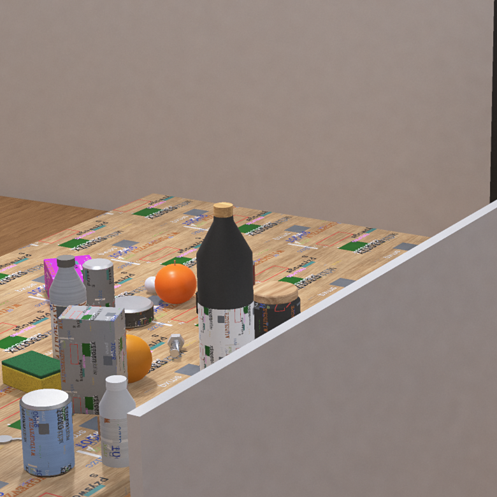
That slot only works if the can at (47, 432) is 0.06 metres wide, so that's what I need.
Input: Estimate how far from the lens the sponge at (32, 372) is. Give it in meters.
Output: 2.78 metres
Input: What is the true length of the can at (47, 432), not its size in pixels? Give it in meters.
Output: 0.12 metres
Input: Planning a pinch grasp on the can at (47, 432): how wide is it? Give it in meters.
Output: 0.07 metres
